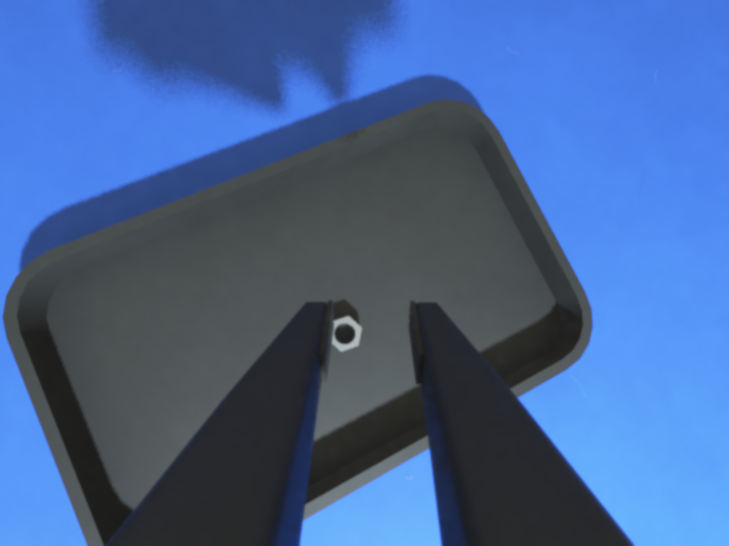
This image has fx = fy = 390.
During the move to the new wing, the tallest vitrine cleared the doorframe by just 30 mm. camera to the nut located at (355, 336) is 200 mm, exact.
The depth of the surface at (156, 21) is 225 mm.
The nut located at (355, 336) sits 200 mm from the camera.
